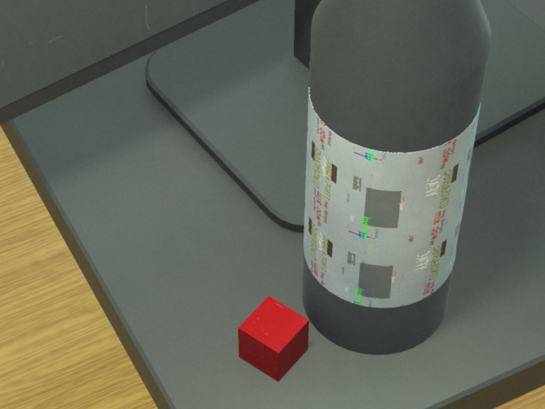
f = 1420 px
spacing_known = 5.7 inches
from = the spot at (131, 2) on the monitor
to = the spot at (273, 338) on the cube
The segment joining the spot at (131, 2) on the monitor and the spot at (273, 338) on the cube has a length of 5.7 inches.
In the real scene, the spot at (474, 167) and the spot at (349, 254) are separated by 5.3 inches, point to point.
